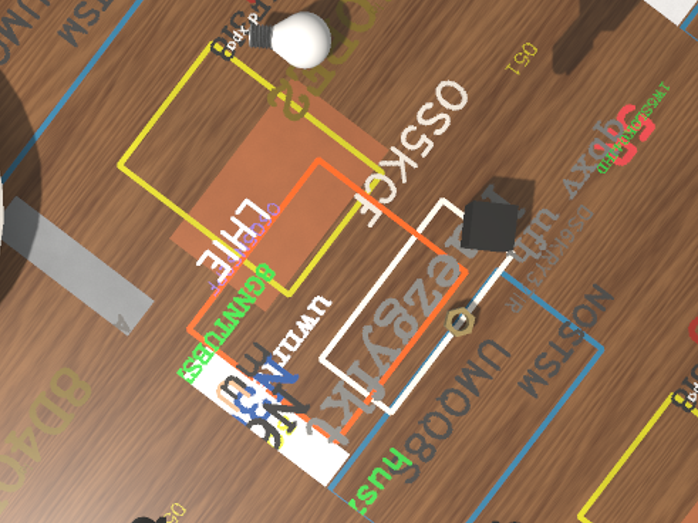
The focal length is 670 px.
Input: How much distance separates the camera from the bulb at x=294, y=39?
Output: 39 cm
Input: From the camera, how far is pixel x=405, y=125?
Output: 42 cm
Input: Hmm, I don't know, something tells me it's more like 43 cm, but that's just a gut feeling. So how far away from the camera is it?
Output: 42 cm
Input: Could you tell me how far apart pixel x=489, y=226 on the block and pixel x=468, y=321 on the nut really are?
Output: 6 cm
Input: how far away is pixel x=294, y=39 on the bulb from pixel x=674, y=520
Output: 36.9 cm
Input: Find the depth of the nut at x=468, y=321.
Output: 41.1 cm
